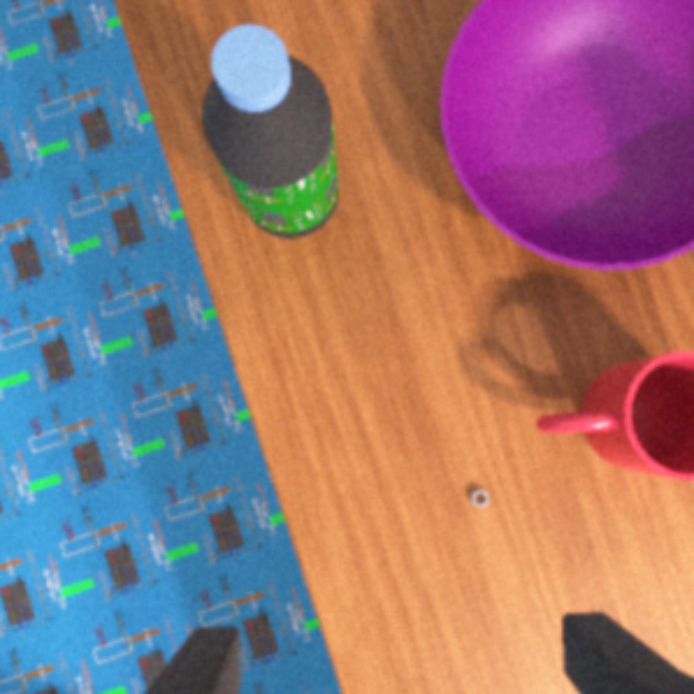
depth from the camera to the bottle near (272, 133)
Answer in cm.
Roughly 32.5 centimetres

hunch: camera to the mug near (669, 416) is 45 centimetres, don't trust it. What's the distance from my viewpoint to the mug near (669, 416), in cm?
Roughly 44.1 centimetres

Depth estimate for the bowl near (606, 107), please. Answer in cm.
Roughly 46 centimetres

